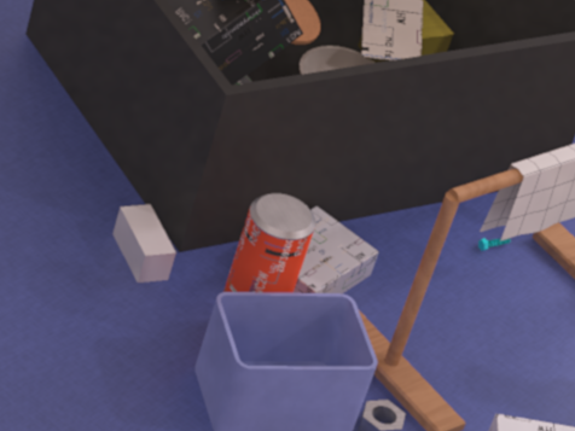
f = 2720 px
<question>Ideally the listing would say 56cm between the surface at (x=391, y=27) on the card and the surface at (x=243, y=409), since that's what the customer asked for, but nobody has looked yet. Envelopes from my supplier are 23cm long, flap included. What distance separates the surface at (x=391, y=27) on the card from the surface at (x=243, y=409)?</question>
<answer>~53cm</answer>
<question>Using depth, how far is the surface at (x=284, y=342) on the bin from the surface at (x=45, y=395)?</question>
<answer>~20cm</answer>
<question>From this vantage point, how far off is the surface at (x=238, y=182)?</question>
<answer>~225cm</answer>
